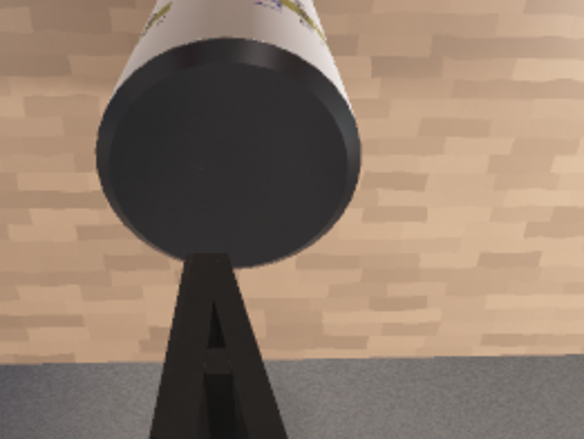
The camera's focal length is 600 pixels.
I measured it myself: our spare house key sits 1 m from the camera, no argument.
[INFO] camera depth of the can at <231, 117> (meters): 0.14
